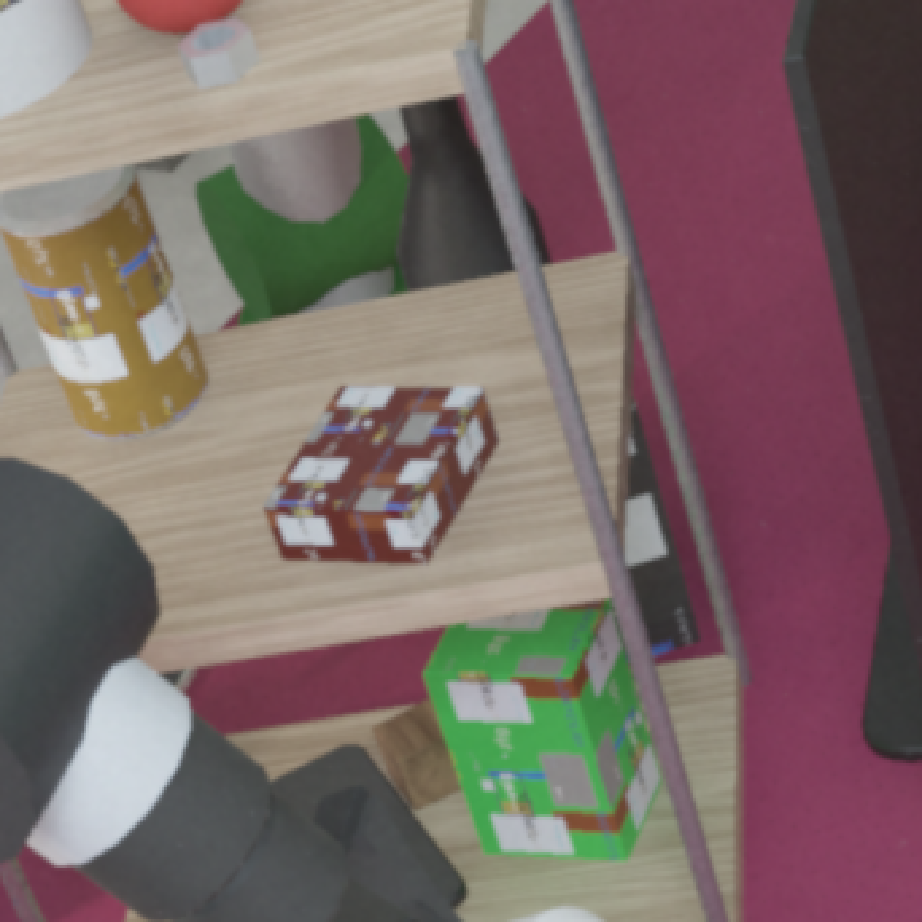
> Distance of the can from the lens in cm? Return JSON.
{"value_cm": 157}
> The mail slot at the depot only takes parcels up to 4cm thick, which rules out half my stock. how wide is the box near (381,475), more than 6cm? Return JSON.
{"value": true}
